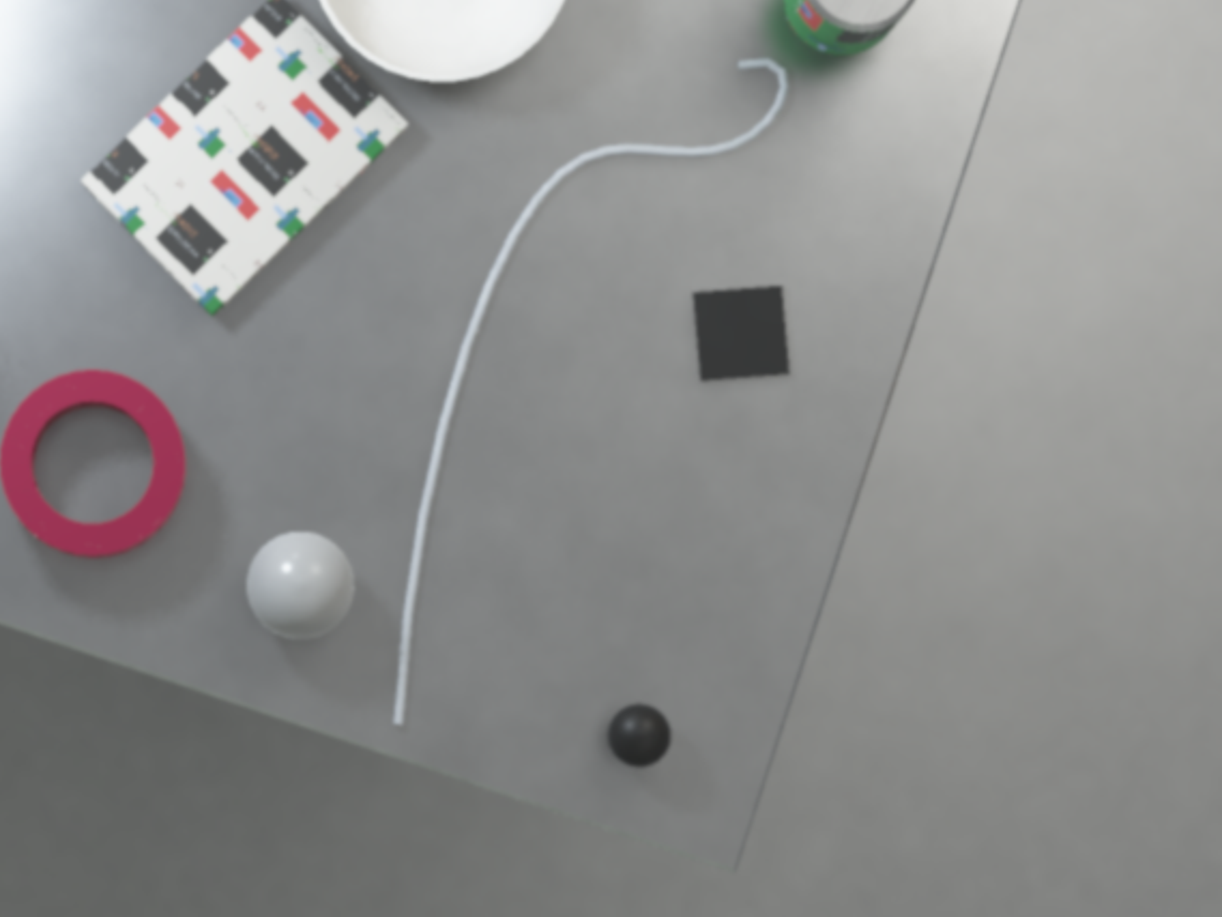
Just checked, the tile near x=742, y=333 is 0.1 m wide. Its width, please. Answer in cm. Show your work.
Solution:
True span = 10.0 cm, as given
There's nothing to calculate: the width is 10.0 cm.
